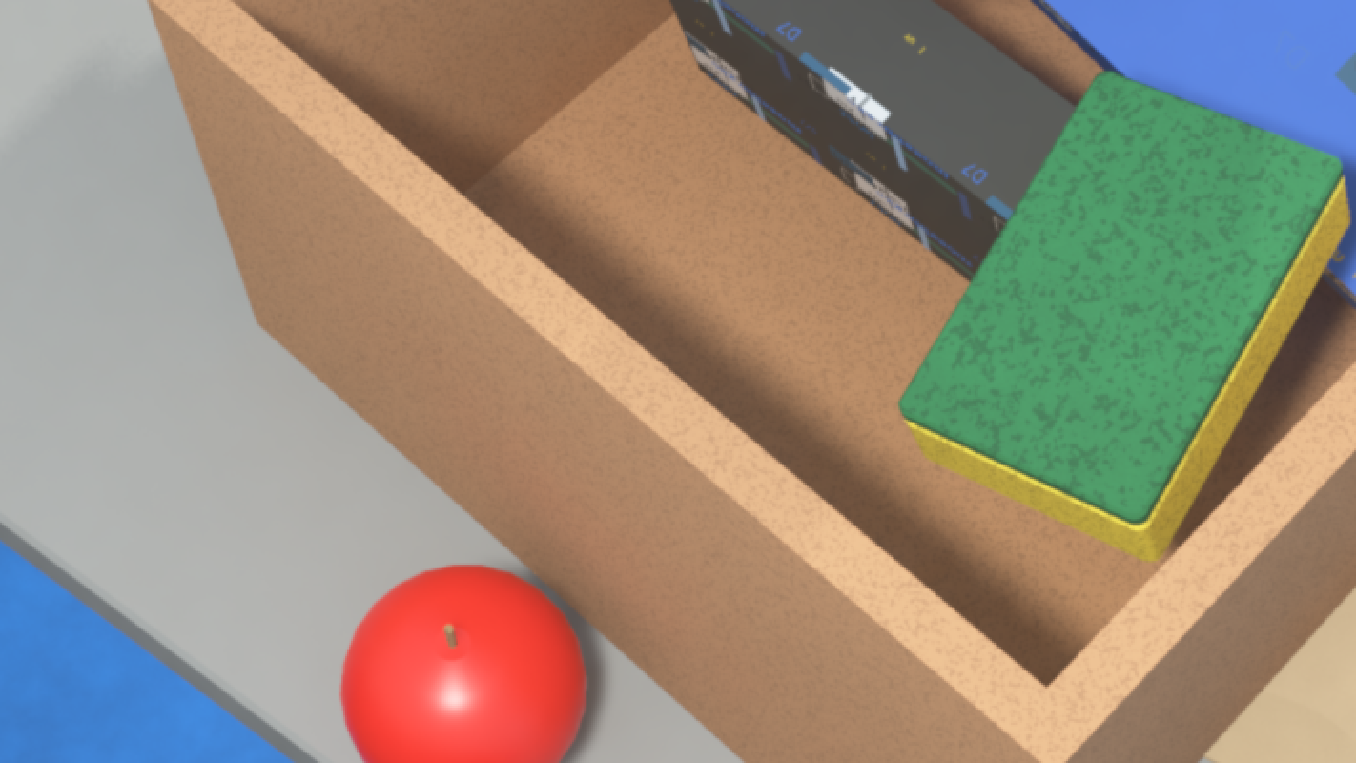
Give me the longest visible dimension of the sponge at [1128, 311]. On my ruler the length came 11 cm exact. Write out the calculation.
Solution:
True size = 11.0 cm (as stated)
So the length is 11.0 cm.
